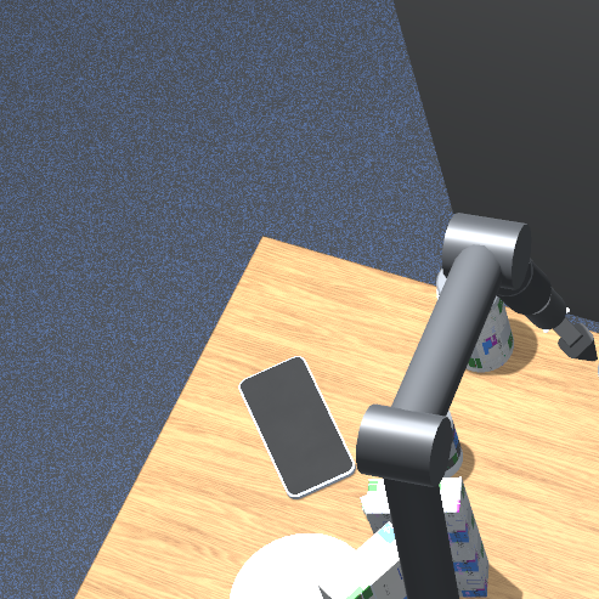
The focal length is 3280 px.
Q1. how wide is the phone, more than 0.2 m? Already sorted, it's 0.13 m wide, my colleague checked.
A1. no

